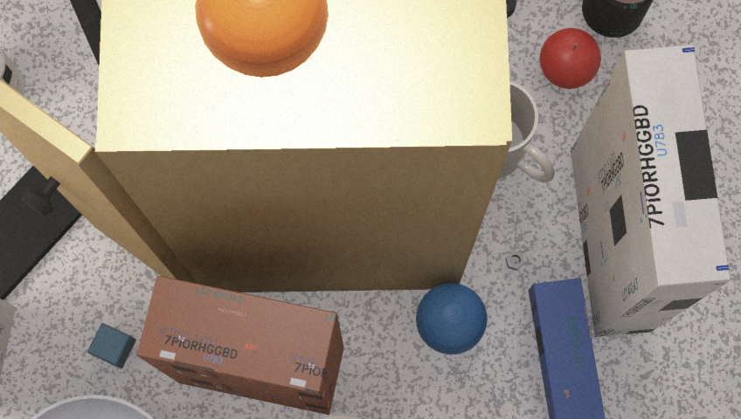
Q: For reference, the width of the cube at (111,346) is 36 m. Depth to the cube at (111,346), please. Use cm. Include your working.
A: 36 m can't be right, so I'll go by the picture.
True size ≈ 3.6 cm
Opposite edges: (94, 337), (128, 354)
Size in the image = √((128 − 94)² + (354 − 337)²) = 38 px
Focal length ≈ 1240 px
Depth = focal length × true size / size in the image = 1240 × 3.6 / 38 = 117.5 cm
